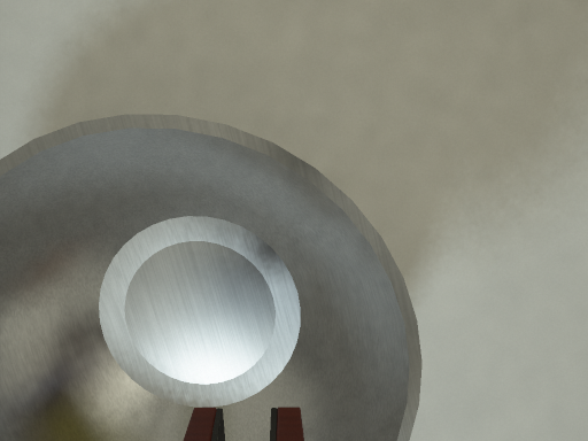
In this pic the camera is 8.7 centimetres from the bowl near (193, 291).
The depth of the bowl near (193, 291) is 8.7 centimetres.
